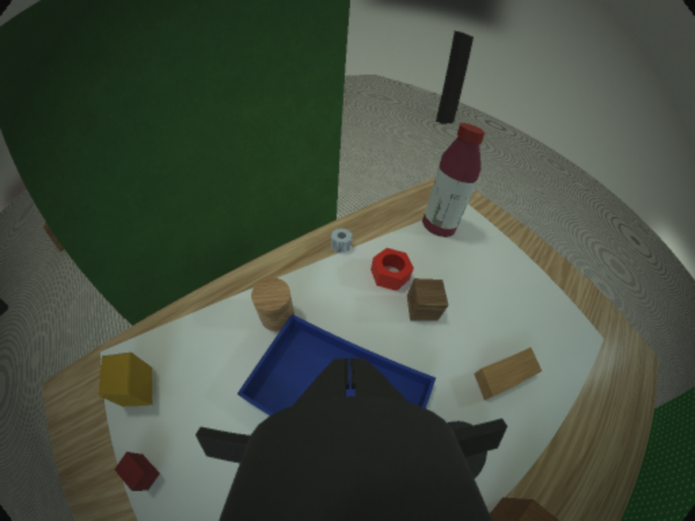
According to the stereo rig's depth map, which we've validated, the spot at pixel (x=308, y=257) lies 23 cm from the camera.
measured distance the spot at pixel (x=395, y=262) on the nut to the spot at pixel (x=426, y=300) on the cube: 5.3 cm.
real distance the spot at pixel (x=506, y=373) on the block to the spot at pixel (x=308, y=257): 18.7 cm.
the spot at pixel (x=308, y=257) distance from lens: 23 cm.
